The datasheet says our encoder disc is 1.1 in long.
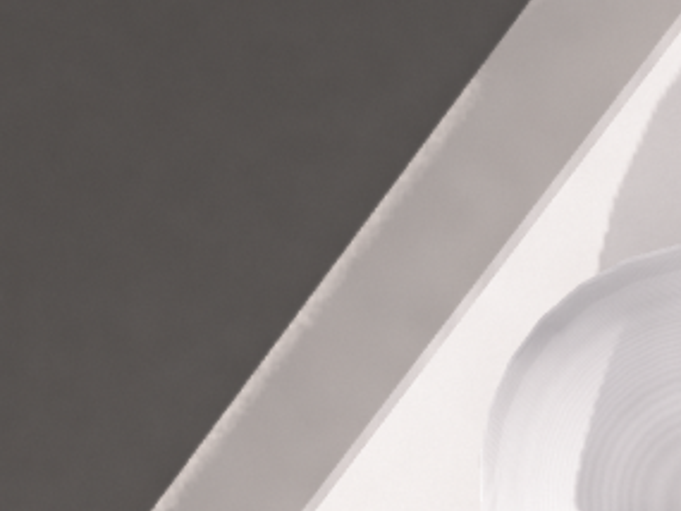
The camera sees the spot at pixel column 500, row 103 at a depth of 37 in.
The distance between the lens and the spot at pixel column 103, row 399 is 29 in.
